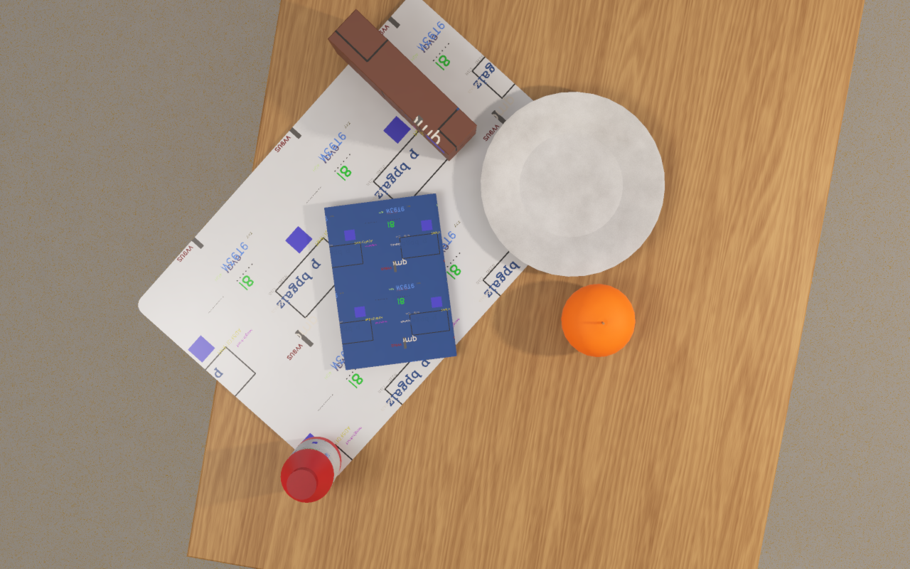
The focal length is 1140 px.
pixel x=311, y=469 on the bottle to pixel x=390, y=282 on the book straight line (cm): 22.3
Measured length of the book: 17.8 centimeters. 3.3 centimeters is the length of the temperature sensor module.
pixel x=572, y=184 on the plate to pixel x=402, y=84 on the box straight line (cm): 22.3
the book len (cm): 17.8
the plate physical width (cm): 19.8
